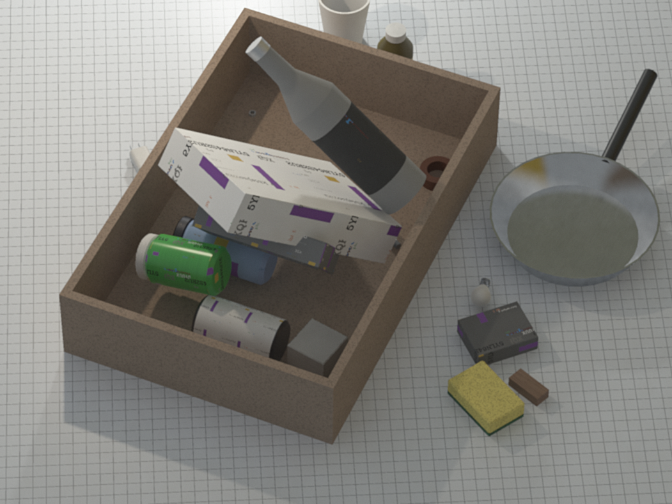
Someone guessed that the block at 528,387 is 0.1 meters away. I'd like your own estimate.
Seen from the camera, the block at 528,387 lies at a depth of 4.4 meters.
